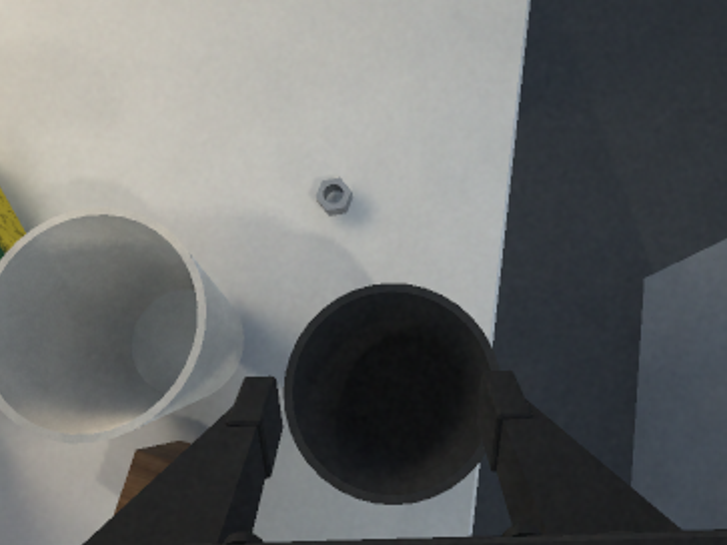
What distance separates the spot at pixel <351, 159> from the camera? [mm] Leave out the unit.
264
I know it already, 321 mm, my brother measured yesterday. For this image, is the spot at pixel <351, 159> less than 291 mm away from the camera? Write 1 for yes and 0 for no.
0
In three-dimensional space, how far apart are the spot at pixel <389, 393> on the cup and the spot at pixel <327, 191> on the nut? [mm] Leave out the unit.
131
